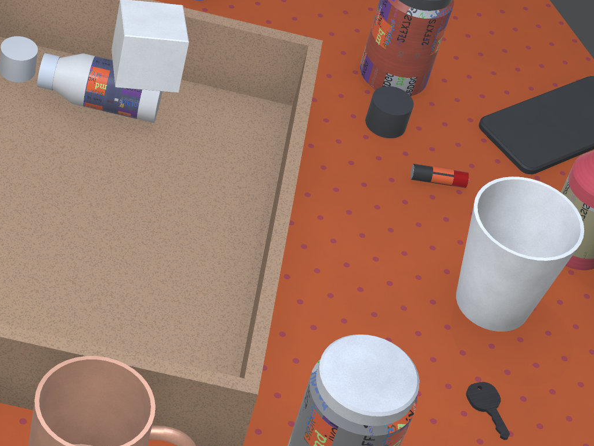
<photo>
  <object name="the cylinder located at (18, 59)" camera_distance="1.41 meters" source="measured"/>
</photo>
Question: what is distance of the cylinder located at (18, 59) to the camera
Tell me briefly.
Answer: That's 1.41 meters.

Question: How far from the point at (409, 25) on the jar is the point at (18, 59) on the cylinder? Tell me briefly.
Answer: 0.34 meters

